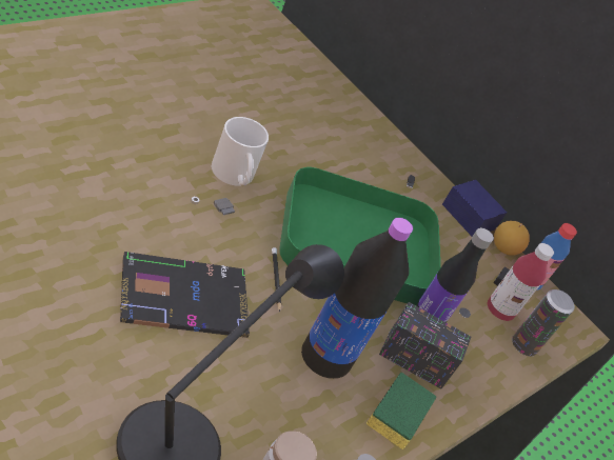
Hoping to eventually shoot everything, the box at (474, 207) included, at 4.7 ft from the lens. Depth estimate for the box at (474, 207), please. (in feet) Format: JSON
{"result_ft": 5.8}
